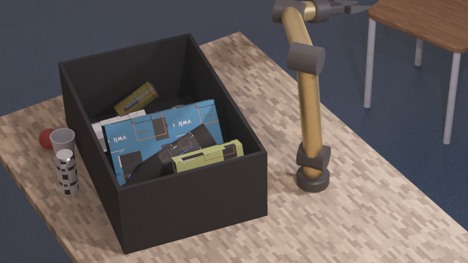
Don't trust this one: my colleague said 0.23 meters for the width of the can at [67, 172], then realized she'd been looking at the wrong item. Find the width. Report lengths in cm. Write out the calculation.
Depth ≈ 317.2 cm
Opposite edges: (57, 174), (76, 171)
Apparent size = √((76 − 57)² + (174 − 171)²) = 19 px
Focal length ≈ 1170 px
Actual size = depth × apparent size ÷ focal length = 317.2 × 19 ÷ 1170 = 5.2 cm
